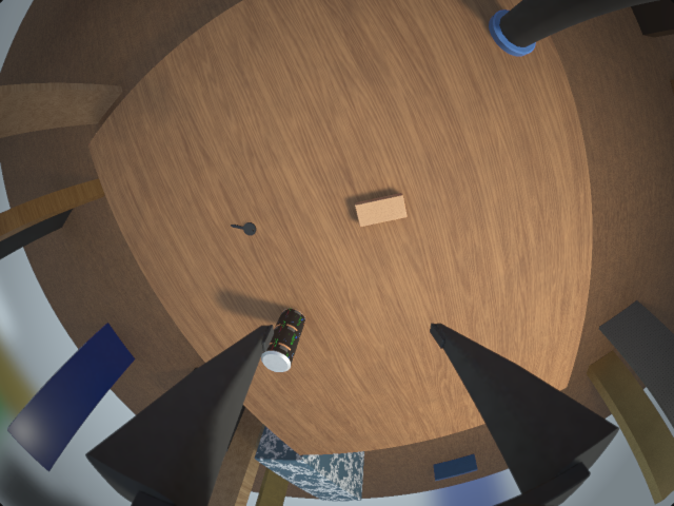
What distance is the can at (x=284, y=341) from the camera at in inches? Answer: 16.8 in from the camera.
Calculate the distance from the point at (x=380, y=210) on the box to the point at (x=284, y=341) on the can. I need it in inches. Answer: Approximately 10.7 in.
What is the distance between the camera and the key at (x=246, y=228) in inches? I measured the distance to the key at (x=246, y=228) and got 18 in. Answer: That's 18 in.
